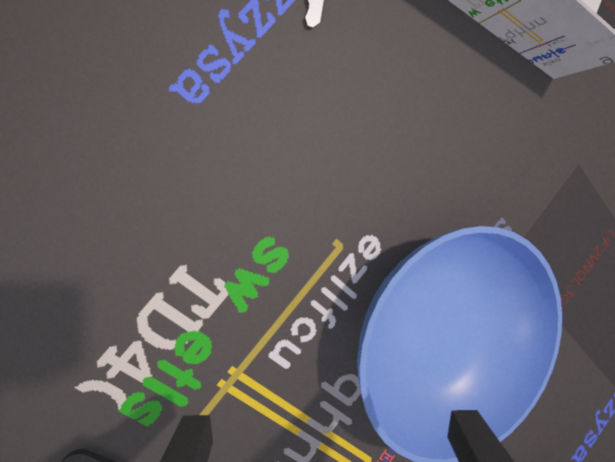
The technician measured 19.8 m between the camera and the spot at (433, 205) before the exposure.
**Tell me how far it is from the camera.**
That 19.8 m doesn't fit this picture. I'd estimate 19.8cm.

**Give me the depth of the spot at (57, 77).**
13.6cm

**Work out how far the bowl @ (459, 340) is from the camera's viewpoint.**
21.2cm

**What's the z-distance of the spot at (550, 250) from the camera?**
23.2cm

